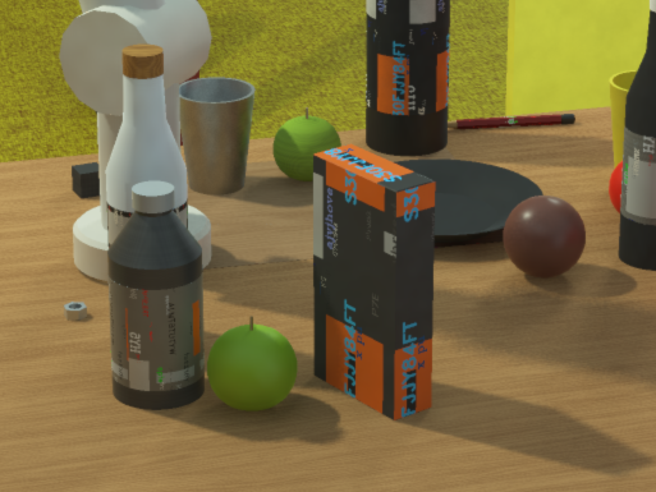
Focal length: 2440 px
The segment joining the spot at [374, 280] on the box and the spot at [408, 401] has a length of 0.09 m.
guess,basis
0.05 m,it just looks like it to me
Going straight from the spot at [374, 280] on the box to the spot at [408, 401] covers 0.09 m.
